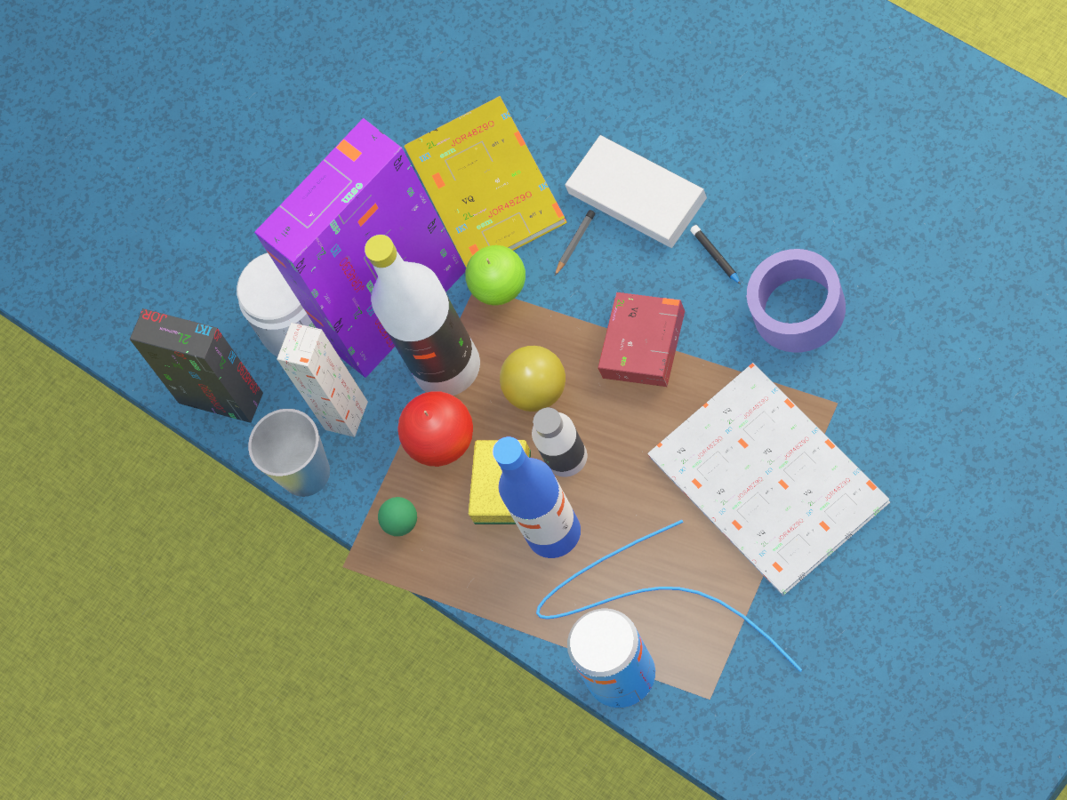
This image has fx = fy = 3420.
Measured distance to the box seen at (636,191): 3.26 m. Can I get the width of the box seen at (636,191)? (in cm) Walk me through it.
Depth: about 326.0 cm (as stated)
Edges: (620, 220), (651, 162)
Span in the image = sqrt((651 - 620)^2 + (220 - 162)^2) = 66 px
Physical span = depth * span in the image / focal length = 326.0 * 66 / 3420 = 6.3 cm
